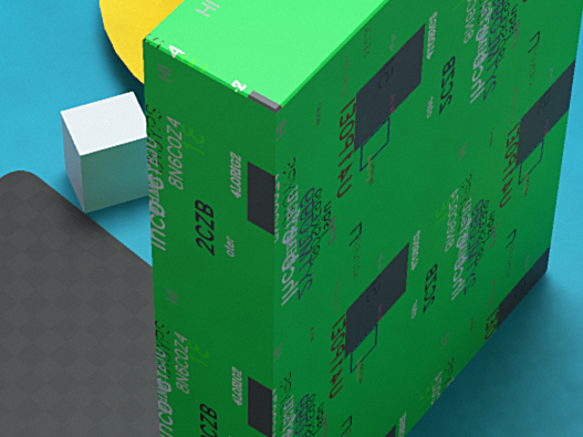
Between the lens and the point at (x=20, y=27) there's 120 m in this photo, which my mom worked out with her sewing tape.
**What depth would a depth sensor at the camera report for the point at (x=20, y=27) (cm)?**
It looks closer to 122 cm, so I'd double-check that 120 m.

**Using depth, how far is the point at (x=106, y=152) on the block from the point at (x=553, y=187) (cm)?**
19.3 cm

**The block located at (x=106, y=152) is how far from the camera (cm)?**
112.2 cm

